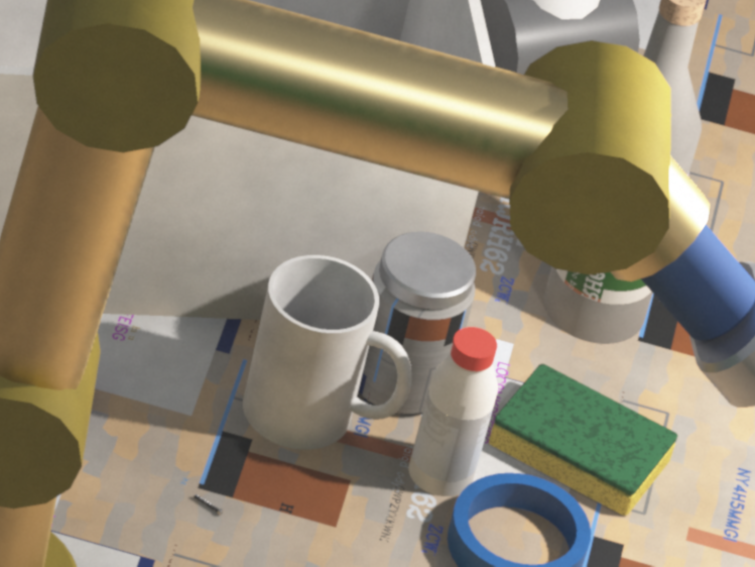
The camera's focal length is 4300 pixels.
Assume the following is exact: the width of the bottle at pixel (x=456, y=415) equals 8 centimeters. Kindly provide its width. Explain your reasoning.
Actual span = 8.0 cm (from the question)
No estimate is needed, so the answer is 8.0 cm.
